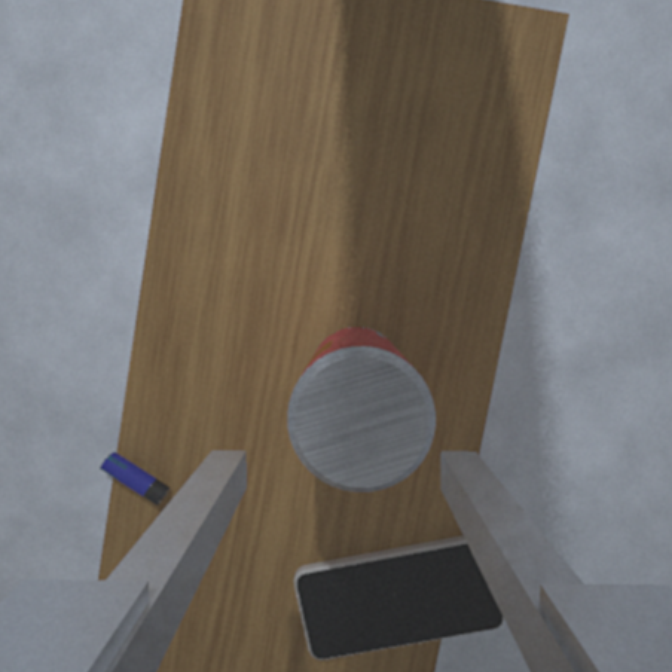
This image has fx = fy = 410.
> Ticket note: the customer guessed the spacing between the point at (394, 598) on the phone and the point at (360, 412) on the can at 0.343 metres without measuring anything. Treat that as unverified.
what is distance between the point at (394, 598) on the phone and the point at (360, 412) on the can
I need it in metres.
0.209 metres.
